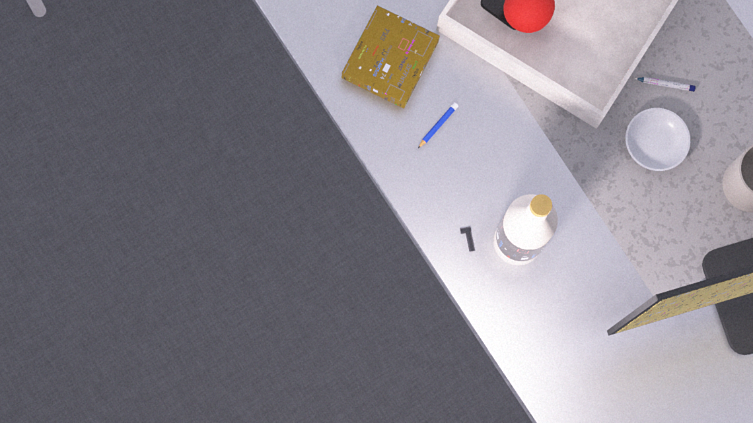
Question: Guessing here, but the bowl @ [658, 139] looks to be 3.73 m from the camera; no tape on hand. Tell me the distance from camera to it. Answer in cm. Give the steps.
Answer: True size ≈ 10.0 cm
Opposite edges: (625, 139), (689, 139)
Apparent size = 689 − 625 = 64 px
Focal length ≈ 1720 px
Distance = focal length × true size ÷ apparent size = 1720 × 10.0 ÷ 64 = 268.8 cm
